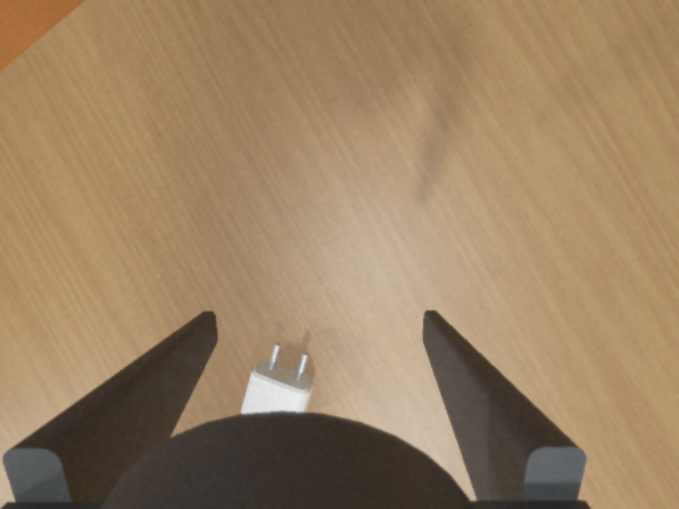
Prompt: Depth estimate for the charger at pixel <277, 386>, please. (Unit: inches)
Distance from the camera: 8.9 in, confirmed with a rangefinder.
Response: 8.9 in.

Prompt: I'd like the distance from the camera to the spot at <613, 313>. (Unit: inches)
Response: About 8.4 in.

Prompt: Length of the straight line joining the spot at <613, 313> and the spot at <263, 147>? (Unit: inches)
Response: About 9.2 in.

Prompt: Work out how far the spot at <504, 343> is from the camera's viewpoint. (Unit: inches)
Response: About 8.9 in.

